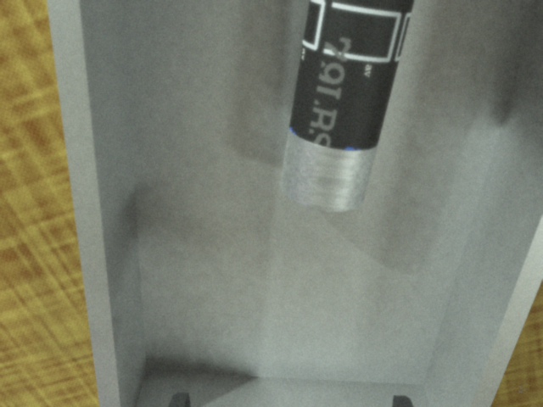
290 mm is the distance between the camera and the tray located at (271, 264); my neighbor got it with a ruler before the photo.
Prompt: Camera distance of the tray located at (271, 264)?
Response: 290 mm.

